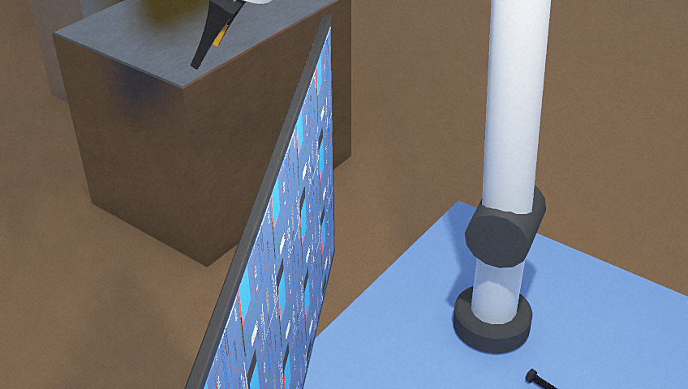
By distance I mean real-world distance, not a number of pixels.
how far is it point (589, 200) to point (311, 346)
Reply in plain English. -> ~168.4 centimetres
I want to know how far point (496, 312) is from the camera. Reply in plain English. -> Estimated at 107 centimetres.
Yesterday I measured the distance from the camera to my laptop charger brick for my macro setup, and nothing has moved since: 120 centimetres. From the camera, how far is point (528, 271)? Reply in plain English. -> Roughly 121.3 centimetres from the viewpoint.
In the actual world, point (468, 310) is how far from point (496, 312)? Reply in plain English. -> Looks like 4.5 centimetres.
